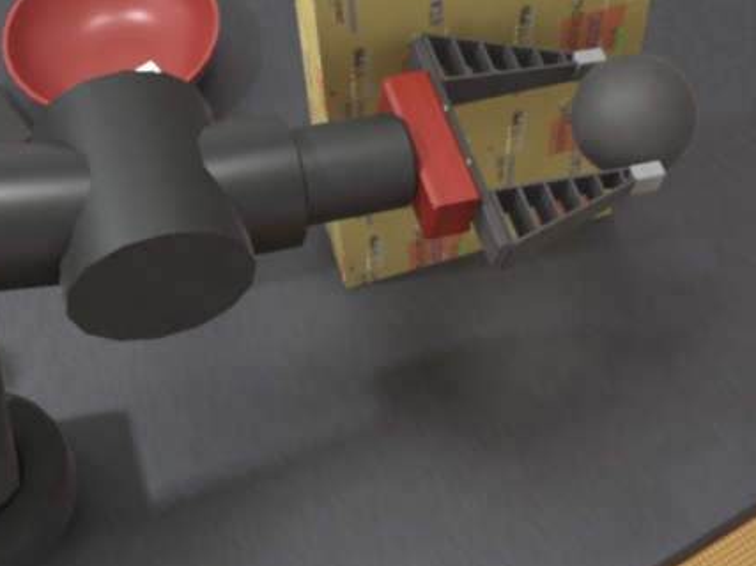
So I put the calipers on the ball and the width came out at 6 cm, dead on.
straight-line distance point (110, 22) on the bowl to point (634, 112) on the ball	46 cm.
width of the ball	6 cm.
